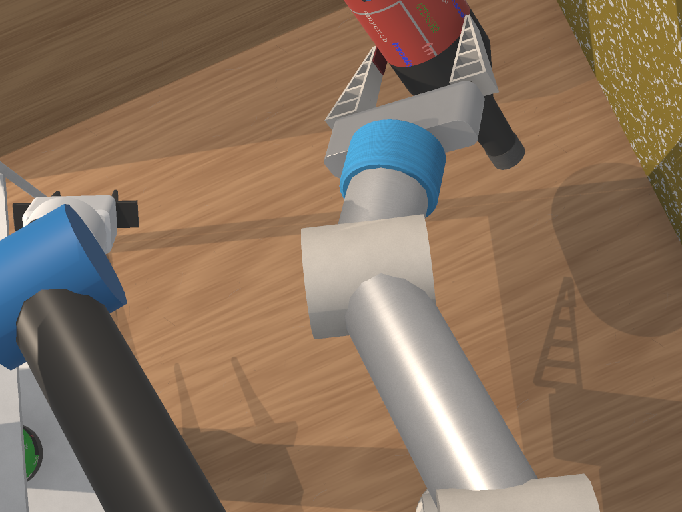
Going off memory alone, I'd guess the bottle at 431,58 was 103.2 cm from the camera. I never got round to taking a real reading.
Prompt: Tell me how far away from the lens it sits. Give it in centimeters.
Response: ~83.6 cm

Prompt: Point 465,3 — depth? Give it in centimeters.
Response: ~84.6 cm

